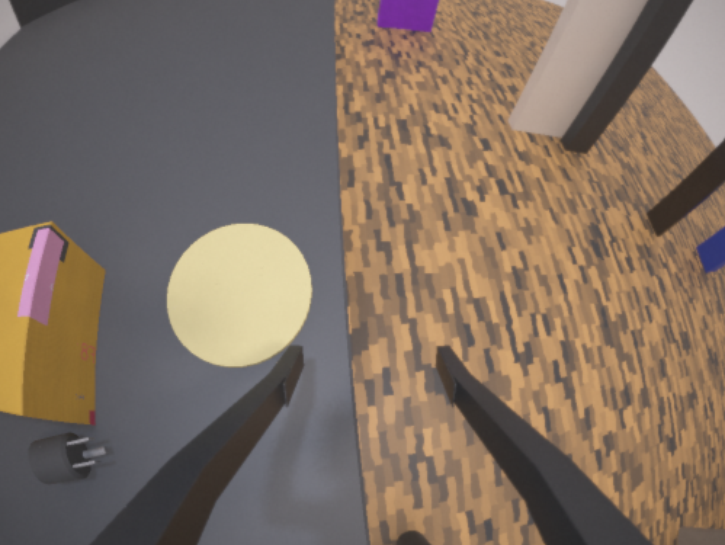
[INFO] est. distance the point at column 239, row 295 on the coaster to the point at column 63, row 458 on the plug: 5.7 in
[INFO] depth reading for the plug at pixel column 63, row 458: 4.4 in
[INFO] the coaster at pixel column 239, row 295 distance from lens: 7.2 in
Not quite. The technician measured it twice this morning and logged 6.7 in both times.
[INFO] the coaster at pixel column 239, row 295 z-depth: 6.7 in
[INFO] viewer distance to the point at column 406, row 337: 39.2 in
